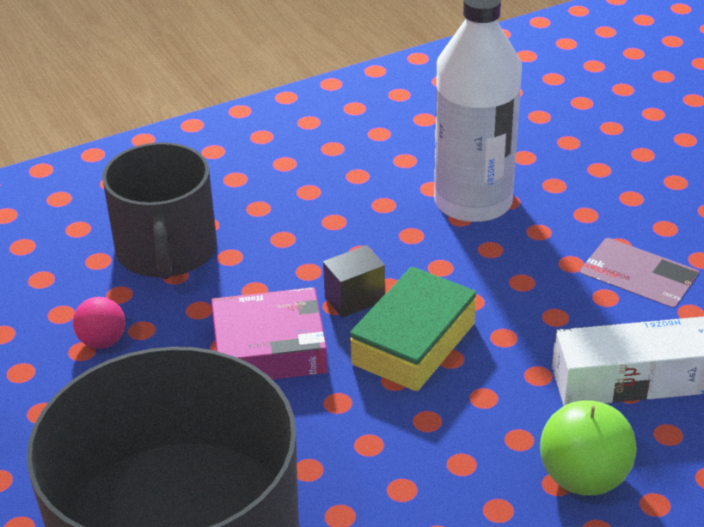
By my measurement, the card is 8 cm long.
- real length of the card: 8 cm.
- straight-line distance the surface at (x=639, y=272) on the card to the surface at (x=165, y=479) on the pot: 41 cm.
